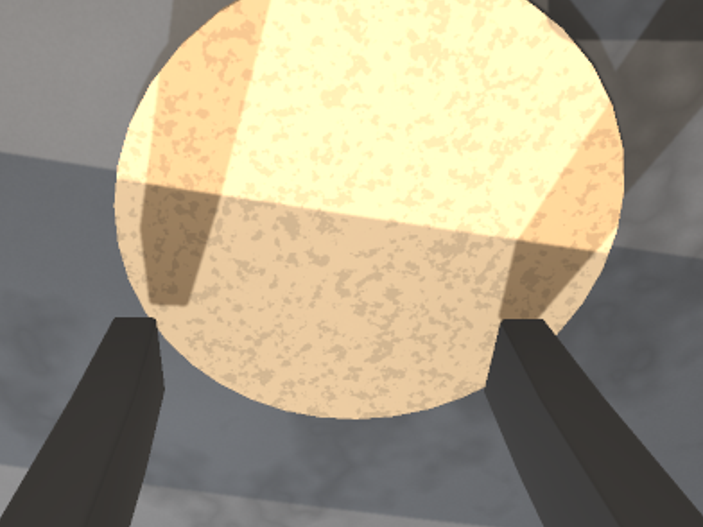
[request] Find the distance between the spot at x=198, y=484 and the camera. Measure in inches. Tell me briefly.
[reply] Maybe 6.5 inches.
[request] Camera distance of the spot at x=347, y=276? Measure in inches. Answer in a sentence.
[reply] It's about 5.1 inches away.
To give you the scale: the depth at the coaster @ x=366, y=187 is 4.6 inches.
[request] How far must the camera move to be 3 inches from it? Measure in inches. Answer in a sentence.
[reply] That comes to 1.6 inches.
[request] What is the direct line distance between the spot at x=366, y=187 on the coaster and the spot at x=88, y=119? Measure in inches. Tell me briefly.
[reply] 2.1 inches
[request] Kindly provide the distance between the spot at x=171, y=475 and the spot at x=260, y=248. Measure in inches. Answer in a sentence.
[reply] I get 3 inches.
